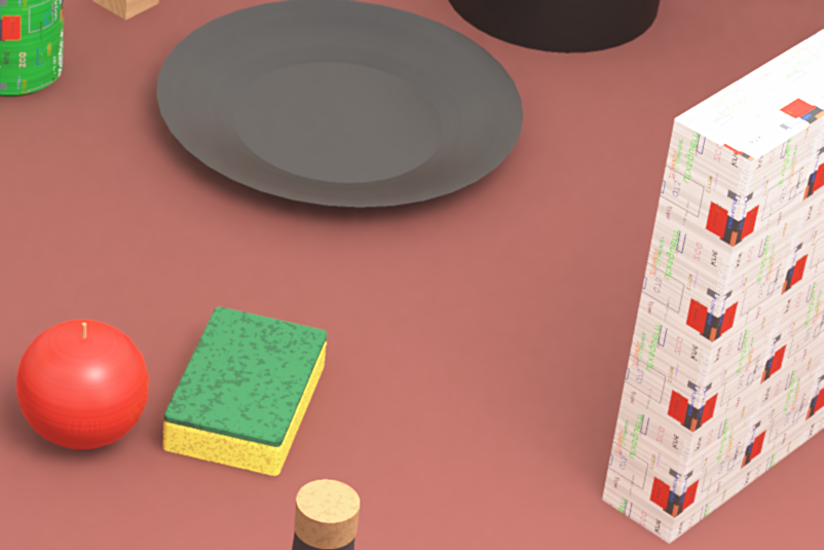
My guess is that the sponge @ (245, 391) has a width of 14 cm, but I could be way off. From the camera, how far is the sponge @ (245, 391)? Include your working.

Physical size ≈ 7.8 cm
Edge pixels: (182, 375), (308, 405)
Size in the image = √((308 - 182)² + (405 - 375)²) = 130 px
Focal length ≈ 2750 px
Distance from the camera = focal length × physical size / size in the image = 2750 × 7.8 / 130 = 165.0 cm
